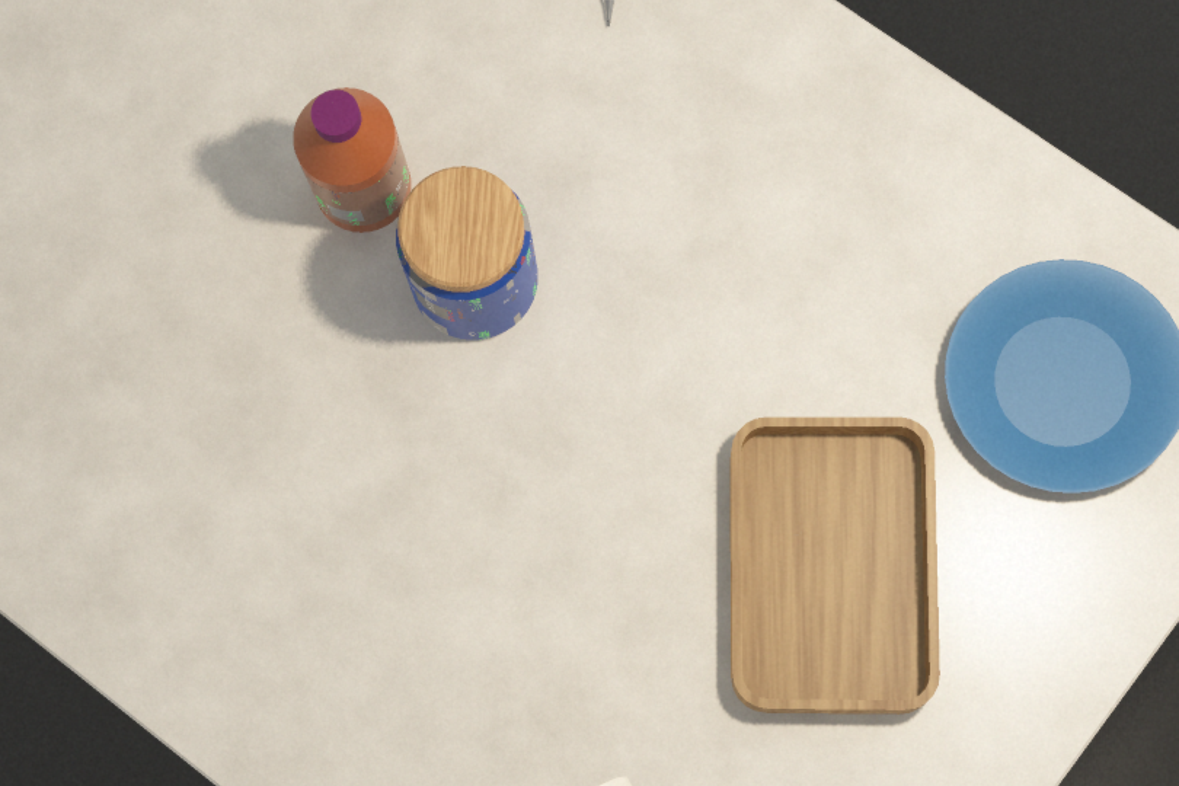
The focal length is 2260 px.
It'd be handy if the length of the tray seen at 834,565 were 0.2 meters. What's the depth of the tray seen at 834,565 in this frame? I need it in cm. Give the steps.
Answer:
Real size ≈ 18.8 cm
Opposite edges: (833, 416), (835, 712)
Size in pixels = √((835 - 833)² + (712 - 416)²) = 296 px
Depth = focal length · real size / size in pixels = 2260 · 18.8 / 296 = 143.5 cm
